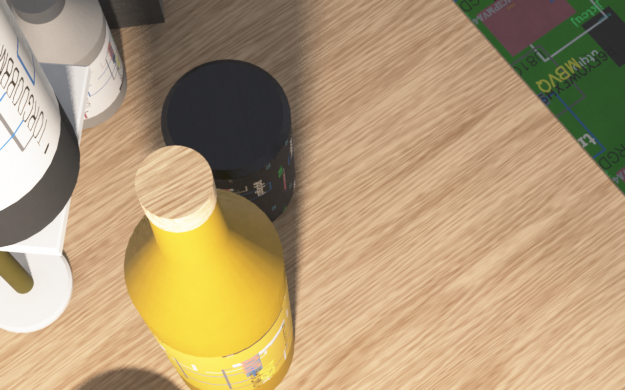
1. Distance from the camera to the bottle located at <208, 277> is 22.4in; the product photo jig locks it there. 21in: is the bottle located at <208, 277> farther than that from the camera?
Yes
